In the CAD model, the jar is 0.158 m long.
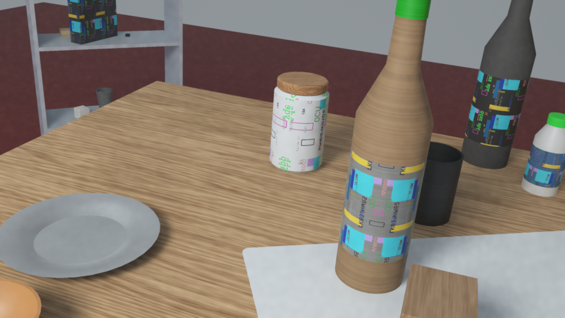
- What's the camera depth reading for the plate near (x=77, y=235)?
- about 0.684 m
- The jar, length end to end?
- 0.158 m
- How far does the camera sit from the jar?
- about 0.849 m
